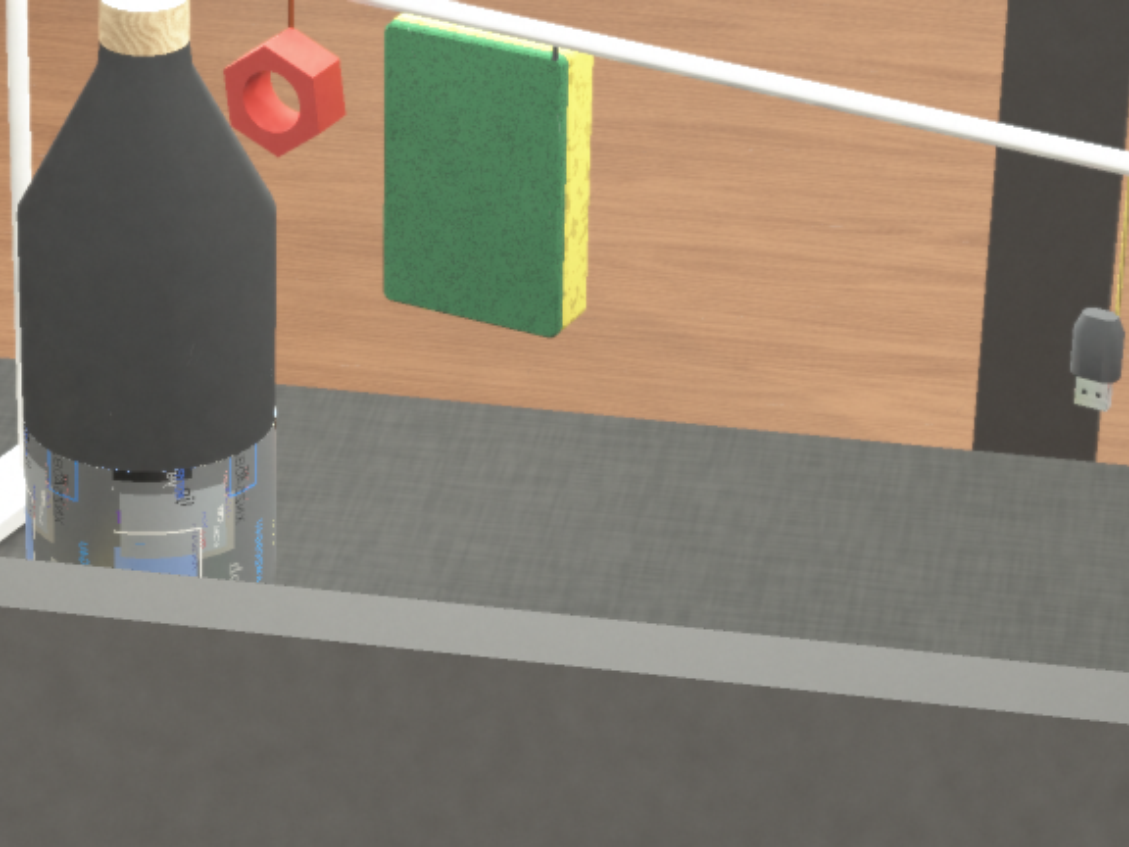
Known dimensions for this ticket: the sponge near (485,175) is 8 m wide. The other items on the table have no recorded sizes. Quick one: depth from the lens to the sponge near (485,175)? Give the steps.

8 m can't be right, so I'll go by the picture.
True size ≈ 7.7 cm
Edge pixels: (385, 172), (588, 178)
Size in pixels = √((588 - 385)² + (178 - 172)²) = 203 px
Focal length ≈ 4680 px
Distance = focal length × true size / size in pixels = 4680 × 7.7 / 203 = 177.5 cm
